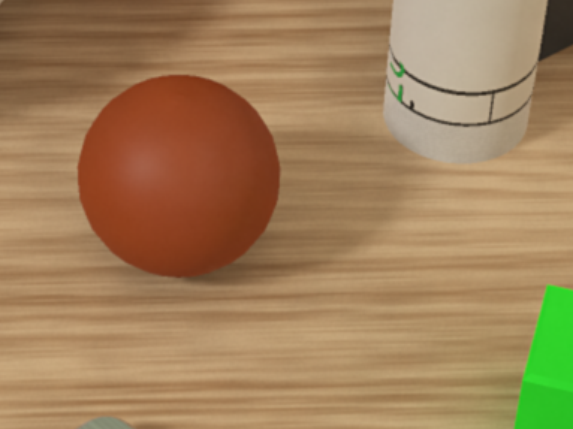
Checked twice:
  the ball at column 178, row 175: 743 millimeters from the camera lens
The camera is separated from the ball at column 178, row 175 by 743 millimeters.
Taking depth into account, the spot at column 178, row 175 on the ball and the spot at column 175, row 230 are 21 millimeters apart.
